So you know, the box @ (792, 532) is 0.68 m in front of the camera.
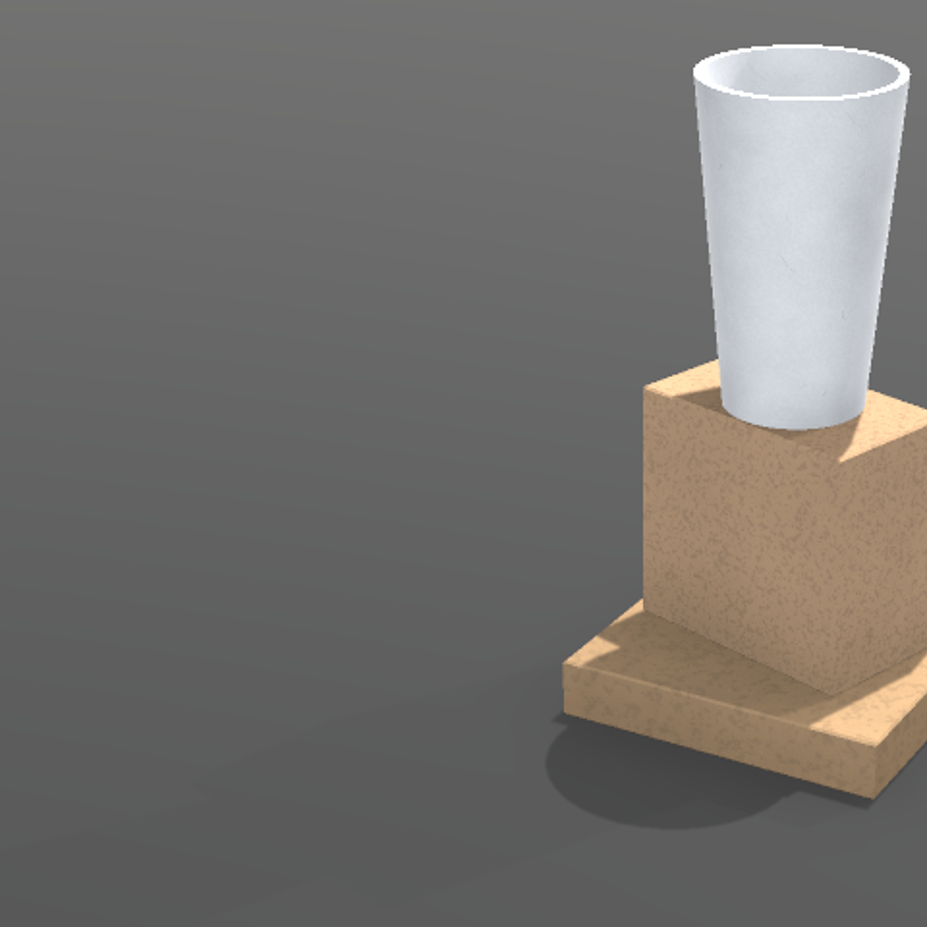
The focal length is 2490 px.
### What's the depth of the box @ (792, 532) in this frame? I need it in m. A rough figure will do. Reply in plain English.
The depth is 0.68 m.

